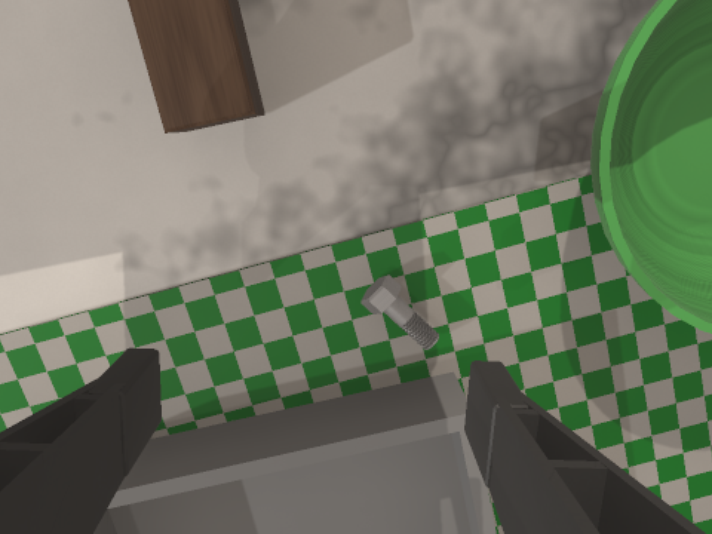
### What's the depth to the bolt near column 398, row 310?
8.2 in.

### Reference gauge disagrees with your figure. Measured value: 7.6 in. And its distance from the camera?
7.6 in.

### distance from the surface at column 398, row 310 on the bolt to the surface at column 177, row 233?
3 in.

